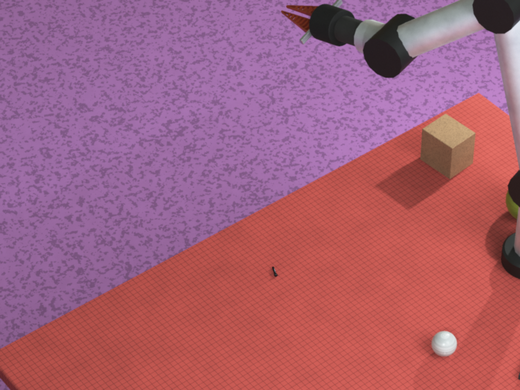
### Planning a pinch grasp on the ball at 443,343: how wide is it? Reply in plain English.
The ball at 443,343 has a width of 4 centimetres.

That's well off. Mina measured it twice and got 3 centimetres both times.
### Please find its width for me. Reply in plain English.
The ball at 443,343 measures 3 centimetres across.

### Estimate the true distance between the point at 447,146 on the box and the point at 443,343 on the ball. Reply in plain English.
As the crow flies, the point at 447,146 on the box to the point at 443,343 on the ball is 32 centimetres.

